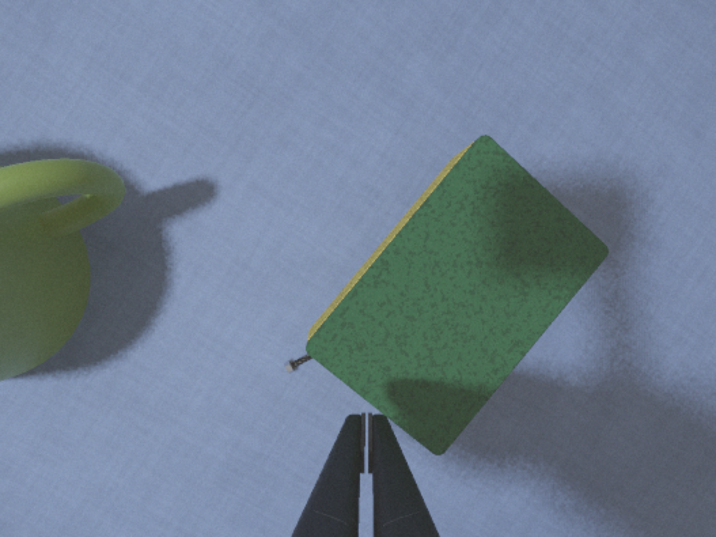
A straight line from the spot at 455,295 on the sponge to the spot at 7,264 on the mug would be 14.4 centimetres long.
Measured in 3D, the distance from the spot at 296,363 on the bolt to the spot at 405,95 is 12.4 centimetres.
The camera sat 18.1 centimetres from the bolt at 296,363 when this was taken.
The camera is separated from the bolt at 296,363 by 18.1 centimetres.
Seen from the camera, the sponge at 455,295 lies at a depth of 15.4 centimetres.
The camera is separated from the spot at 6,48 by 17.2 centimetres.
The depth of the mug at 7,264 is 13.1 centimetres.
